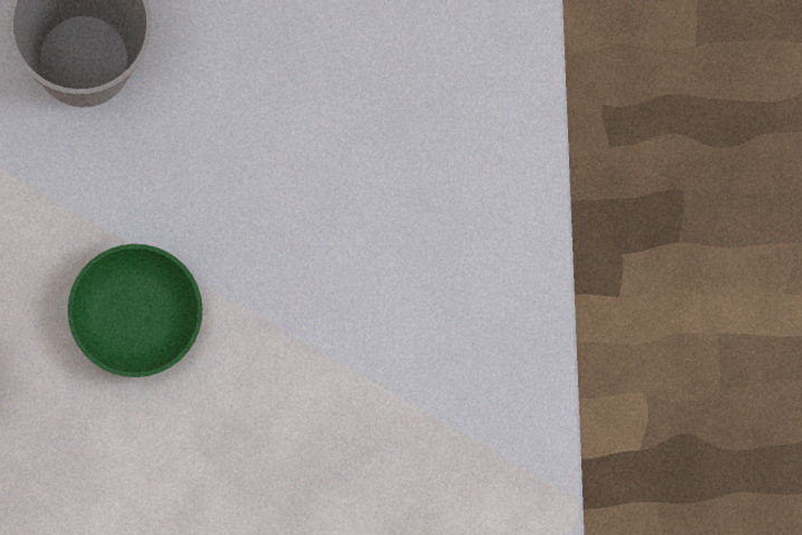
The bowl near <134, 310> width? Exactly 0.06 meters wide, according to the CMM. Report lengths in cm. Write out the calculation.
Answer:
Actual size: about 6.0 cm (your figure)
There's nothing to calculate: the width is 6.0 cm.
